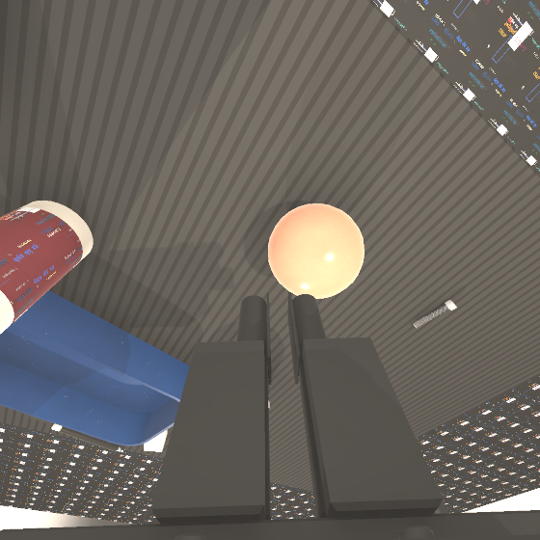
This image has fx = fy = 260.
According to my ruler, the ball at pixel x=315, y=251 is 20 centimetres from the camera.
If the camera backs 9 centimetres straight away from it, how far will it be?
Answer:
It works out to 29 centimetres.
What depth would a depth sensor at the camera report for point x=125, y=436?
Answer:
It's 43.4 centimetres away.
